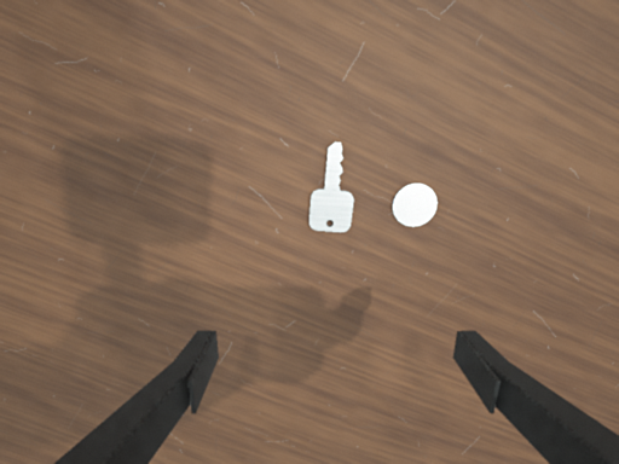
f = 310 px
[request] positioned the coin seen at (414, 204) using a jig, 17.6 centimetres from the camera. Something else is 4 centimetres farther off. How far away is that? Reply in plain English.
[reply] Going by the figure you gave, it's 21.6 centimetres.
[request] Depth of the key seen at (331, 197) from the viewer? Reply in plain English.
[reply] The depth is 17.4 centimetres.
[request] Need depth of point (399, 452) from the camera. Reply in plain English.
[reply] 23.4 centimetres.
